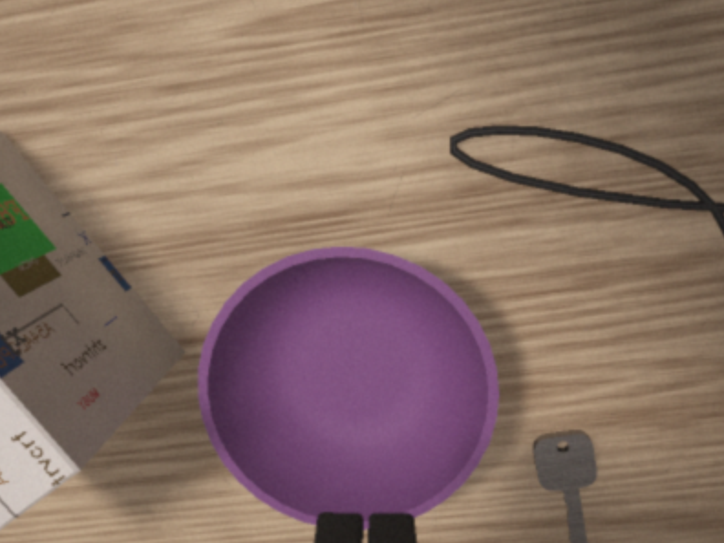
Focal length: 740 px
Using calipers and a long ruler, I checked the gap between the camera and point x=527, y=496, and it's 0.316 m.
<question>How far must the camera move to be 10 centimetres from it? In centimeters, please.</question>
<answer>21.6 centimetres</answer>
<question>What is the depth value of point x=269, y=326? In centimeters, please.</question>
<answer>29.5 centimetres</answer>
